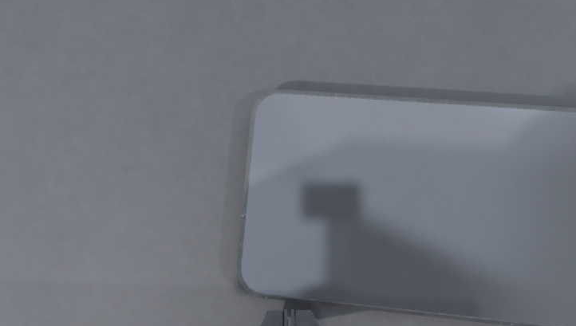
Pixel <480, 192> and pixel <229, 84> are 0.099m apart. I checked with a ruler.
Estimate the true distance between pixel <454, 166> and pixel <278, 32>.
approx. 0.082m
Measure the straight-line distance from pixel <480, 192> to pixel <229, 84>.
0.099m
